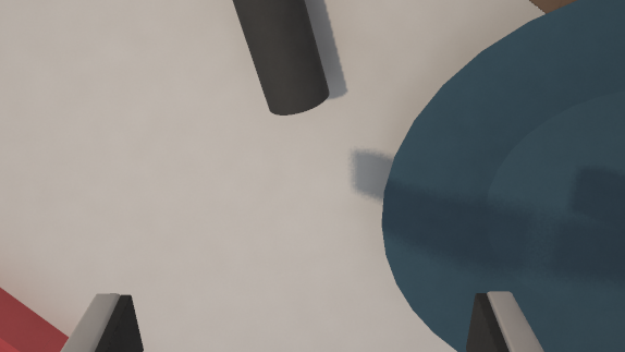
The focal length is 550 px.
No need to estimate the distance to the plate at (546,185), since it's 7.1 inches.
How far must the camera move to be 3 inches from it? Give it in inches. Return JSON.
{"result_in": 4.1}
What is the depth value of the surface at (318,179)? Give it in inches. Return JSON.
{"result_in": 8}
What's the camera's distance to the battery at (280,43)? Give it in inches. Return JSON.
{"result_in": 6.1}
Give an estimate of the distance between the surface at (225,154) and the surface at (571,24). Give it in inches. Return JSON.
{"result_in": 4.8}
